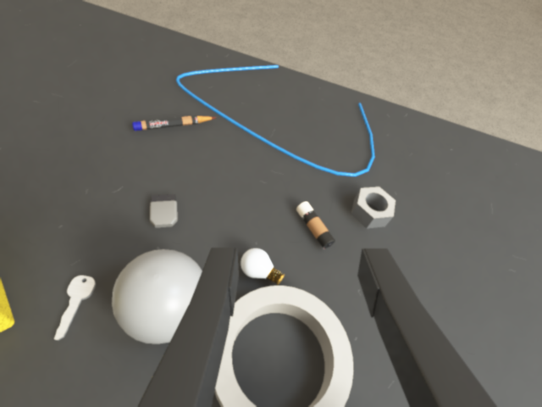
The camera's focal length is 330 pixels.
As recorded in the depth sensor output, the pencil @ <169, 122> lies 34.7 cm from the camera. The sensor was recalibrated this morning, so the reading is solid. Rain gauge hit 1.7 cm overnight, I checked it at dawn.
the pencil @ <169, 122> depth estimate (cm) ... 34.7
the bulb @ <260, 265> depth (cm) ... 25.3
